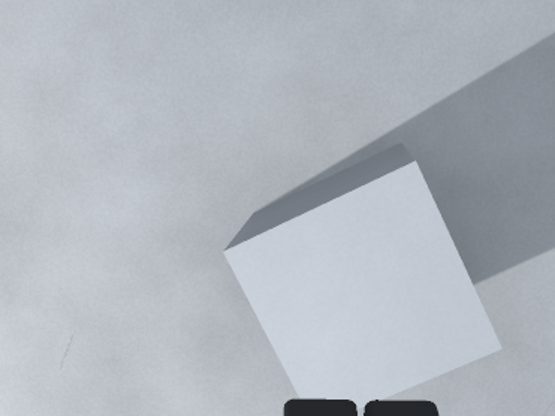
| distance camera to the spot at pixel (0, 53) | 7.5 in |
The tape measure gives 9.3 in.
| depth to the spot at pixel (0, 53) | 9.3 in |
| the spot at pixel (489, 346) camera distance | 7 in |
